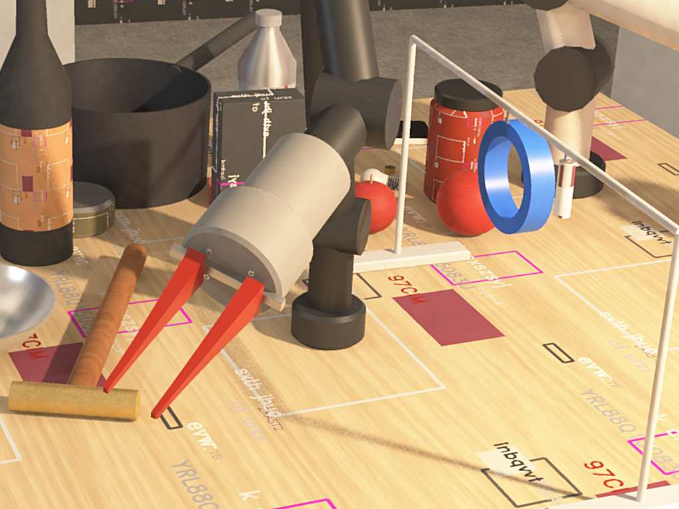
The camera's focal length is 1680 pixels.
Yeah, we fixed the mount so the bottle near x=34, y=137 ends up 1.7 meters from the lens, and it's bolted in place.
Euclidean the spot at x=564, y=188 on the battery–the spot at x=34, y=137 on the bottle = 0.57 meters
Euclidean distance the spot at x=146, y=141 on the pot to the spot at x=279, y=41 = 0.21 meters
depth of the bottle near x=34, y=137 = 1.7 meters
